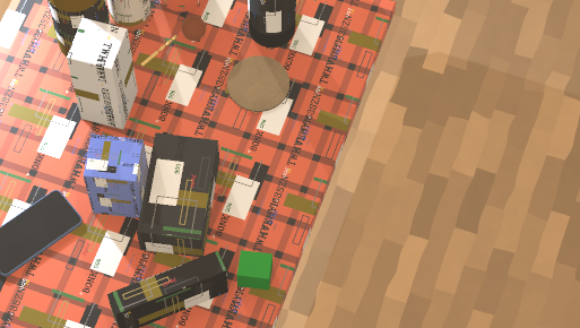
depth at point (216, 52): 8.2 ft
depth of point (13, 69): 8.2 ft
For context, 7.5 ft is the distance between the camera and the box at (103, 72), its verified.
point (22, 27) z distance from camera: 8.3 ft
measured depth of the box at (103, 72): 7.5 ft
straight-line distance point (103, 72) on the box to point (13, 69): 0.9 ft
